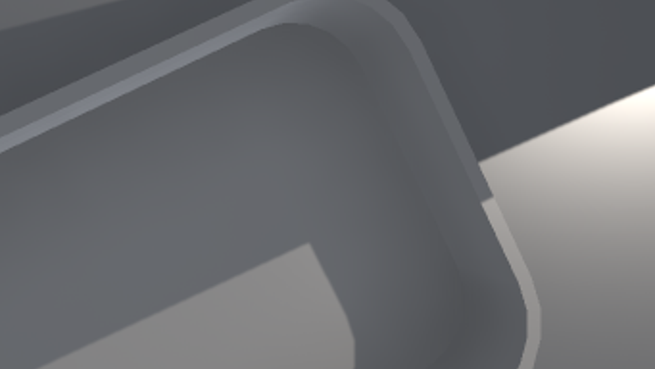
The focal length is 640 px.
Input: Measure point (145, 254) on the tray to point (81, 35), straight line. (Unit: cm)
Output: 6.4 centimetres
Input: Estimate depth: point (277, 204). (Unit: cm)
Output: 19.3 centimetres
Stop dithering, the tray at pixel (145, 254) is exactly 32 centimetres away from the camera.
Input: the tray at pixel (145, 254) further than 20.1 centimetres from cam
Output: yes
